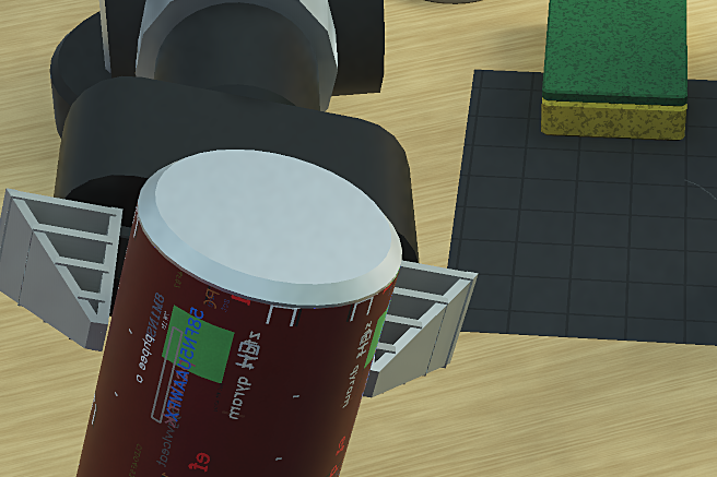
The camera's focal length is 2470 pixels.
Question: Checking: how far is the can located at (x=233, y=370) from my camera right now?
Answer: 66 centimetres

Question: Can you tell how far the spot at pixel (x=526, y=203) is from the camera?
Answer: 110 centimetres

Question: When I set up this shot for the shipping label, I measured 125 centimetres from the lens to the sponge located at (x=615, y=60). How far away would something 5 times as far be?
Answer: 625 centimetres

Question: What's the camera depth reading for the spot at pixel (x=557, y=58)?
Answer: 125 centimetres

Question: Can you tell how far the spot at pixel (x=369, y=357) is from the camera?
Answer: 75 centimetres

